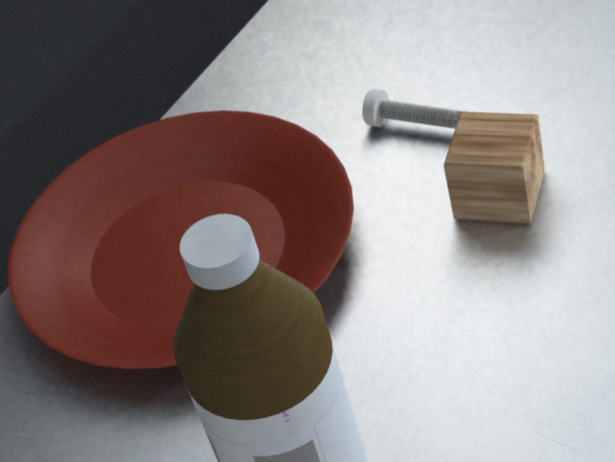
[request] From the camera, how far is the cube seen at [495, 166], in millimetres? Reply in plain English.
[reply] Roughly 793 millimetres.
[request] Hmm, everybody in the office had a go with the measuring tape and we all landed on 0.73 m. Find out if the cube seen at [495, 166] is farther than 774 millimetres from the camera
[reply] no
